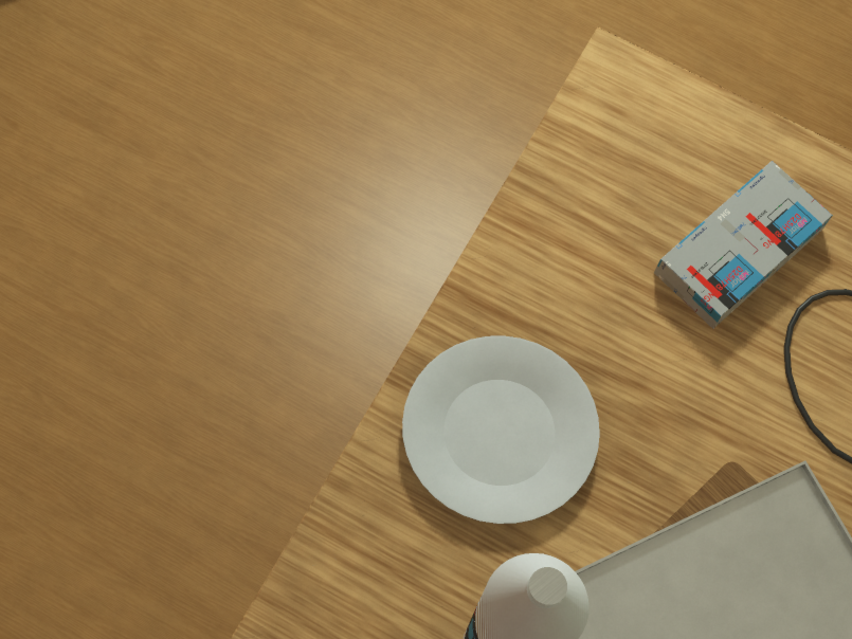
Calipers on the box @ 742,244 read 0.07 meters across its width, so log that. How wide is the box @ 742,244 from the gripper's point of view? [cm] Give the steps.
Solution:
Physical size ≈ 7.0 cm (given)
Answer: 7.0 cm
